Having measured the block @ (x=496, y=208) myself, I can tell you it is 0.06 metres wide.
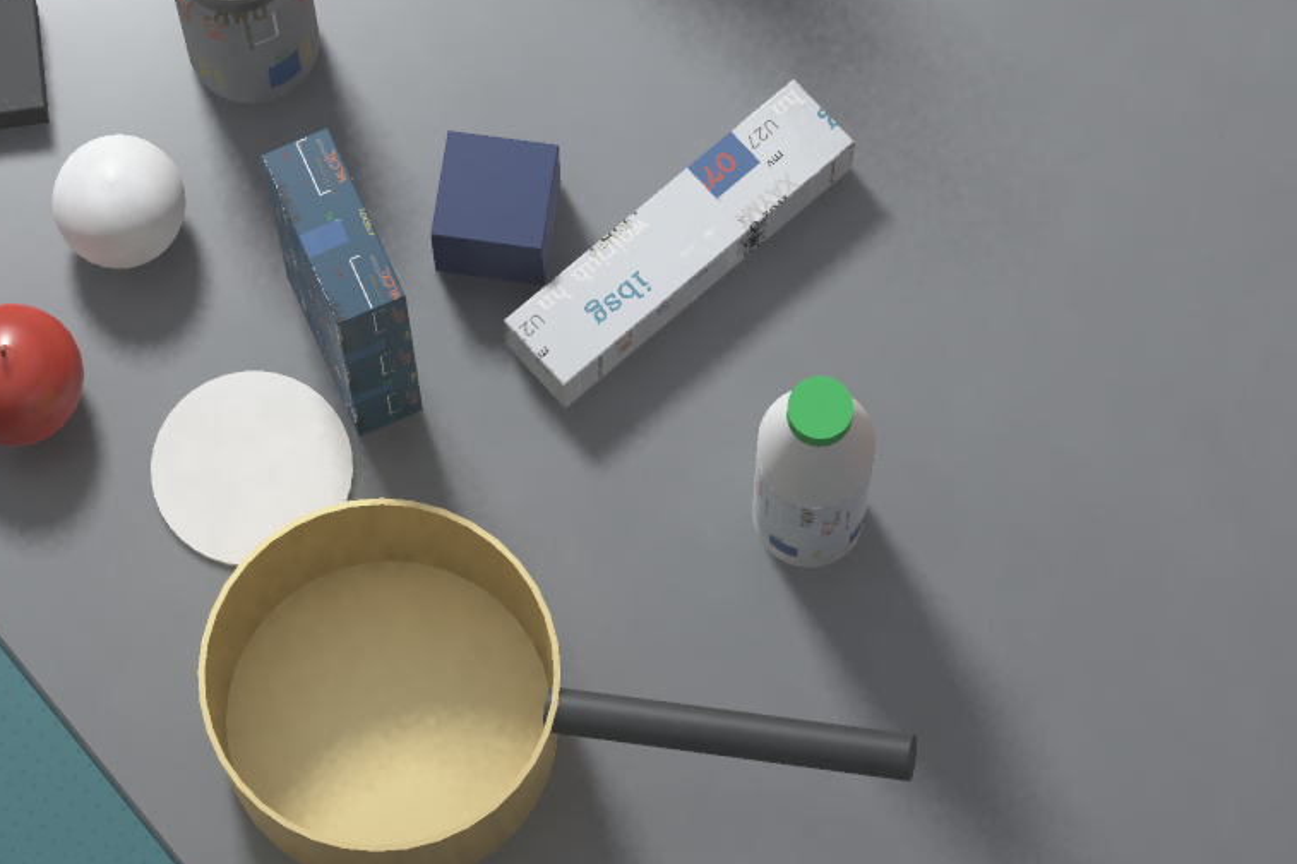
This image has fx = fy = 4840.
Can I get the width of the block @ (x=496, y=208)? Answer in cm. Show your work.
Physical size ≈ 6.0 cm (your figure)
No estimate is needed, so the answer is 6.0 cm.
